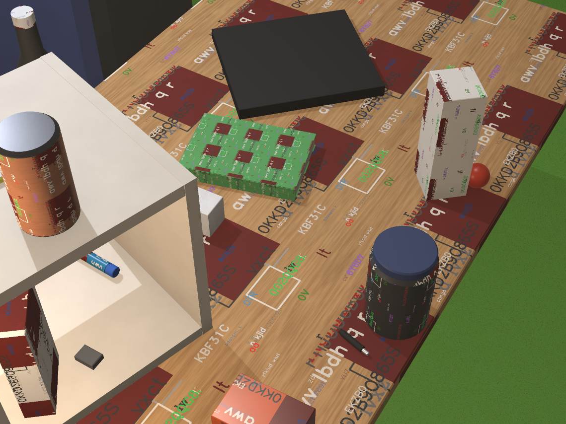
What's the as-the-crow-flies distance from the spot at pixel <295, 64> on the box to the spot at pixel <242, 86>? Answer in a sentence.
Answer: The segment joining the spot at pixel <295, 64> on the box and the spot at pixel <242, 86> has a length of 0.112 m.
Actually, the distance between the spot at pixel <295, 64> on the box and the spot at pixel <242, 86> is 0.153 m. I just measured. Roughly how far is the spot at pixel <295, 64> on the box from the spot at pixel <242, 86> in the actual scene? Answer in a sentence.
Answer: Between the spot at pixel <295, 64> on the box and the spot at pixel <242, 86>, the distance is 0.153 m.
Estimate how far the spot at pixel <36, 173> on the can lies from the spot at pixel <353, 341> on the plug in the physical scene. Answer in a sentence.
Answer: As the crow flies, the spot at pixel <353, 341> on the plug to the spot at pixel <36, 173> on the can is 0.691 m.
